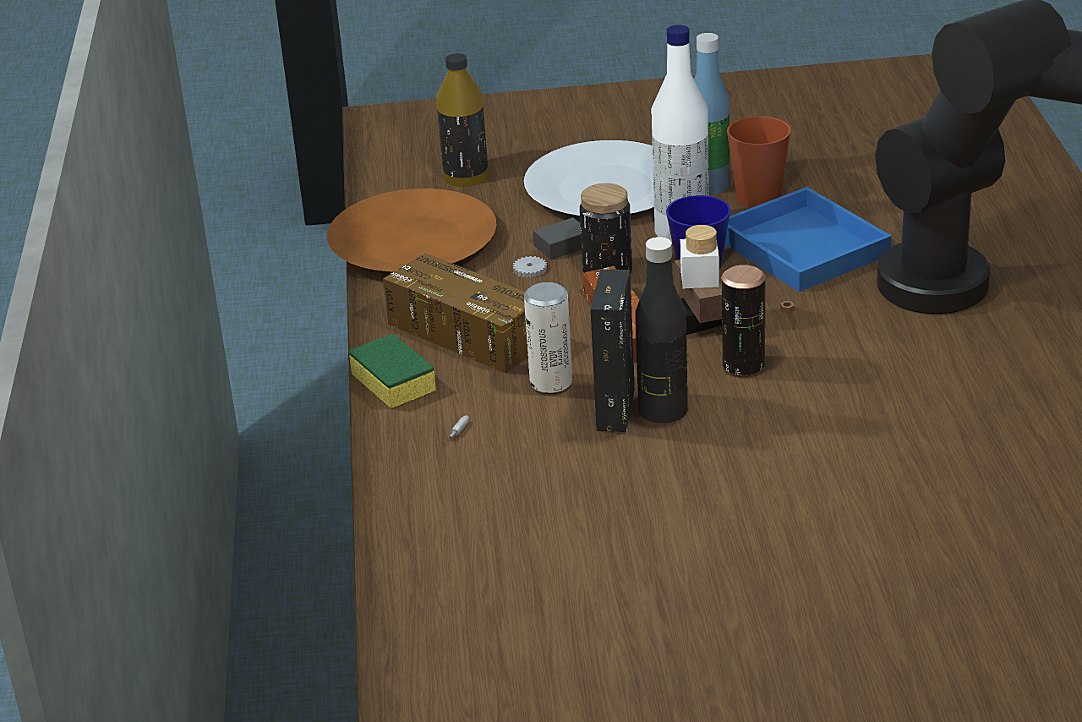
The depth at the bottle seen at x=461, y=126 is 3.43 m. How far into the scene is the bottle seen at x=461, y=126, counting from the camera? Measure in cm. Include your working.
Depth = 343.0 cm (given)
There's nothing to calculate: the depth is 343.0 cm.
